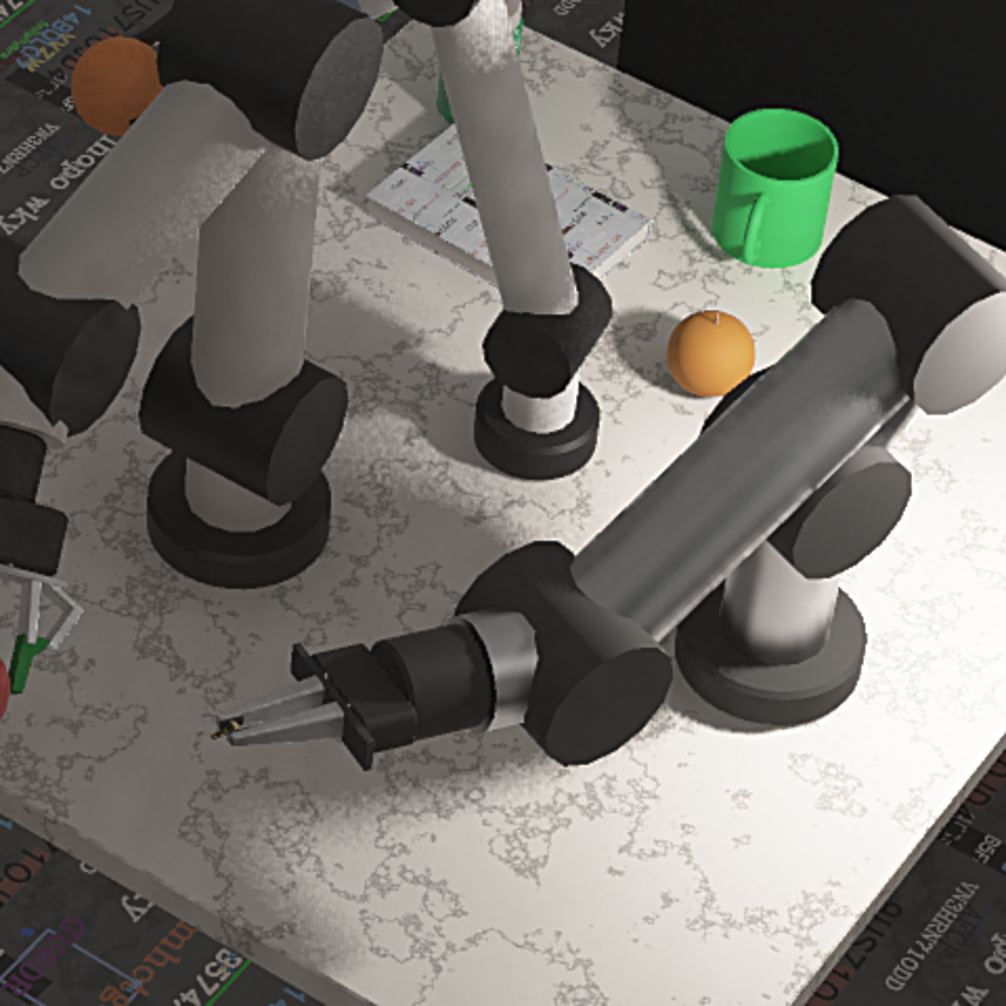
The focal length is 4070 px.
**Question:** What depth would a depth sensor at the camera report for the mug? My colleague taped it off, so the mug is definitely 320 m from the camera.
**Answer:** About 3.16 m, going by the photo. Is 320 m a typo?

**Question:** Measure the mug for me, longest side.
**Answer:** 0.13 m.

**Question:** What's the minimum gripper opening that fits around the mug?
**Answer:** 0.09 m.

